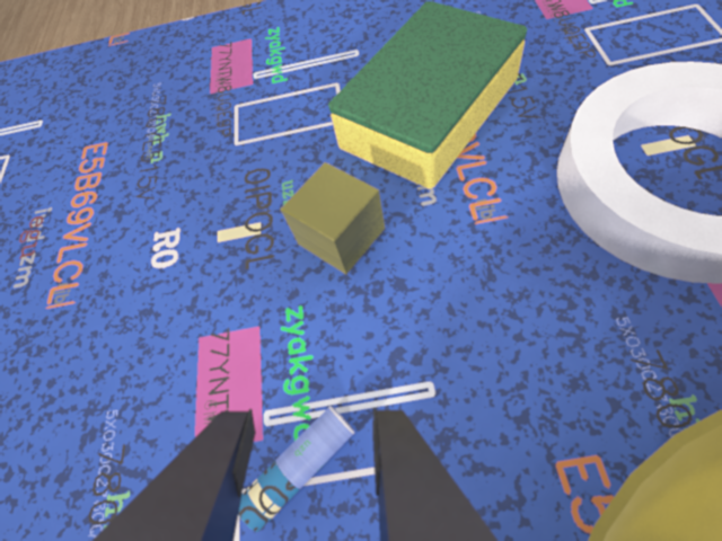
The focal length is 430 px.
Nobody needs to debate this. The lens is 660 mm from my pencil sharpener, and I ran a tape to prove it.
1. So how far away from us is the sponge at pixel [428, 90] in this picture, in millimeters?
216 mm
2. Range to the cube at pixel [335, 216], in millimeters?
188 mm
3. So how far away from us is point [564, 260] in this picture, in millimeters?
198 mm
